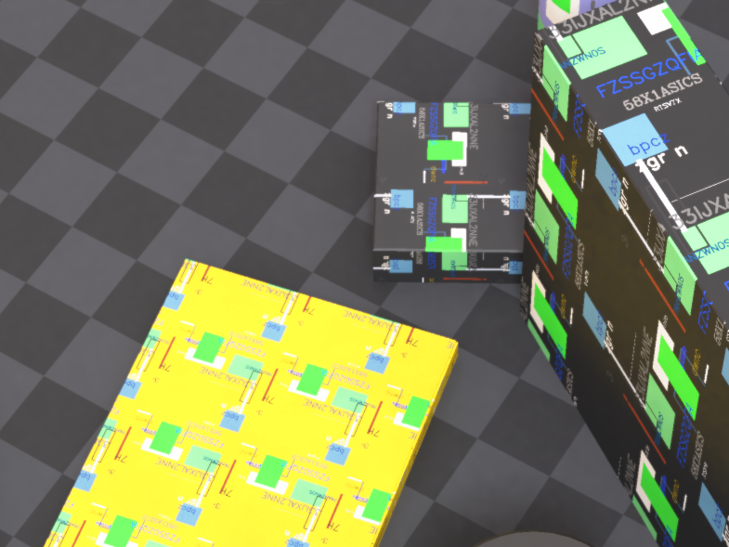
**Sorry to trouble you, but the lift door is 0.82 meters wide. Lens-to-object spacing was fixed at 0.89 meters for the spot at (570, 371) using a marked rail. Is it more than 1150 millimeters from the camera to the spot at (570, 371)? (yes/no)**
No.

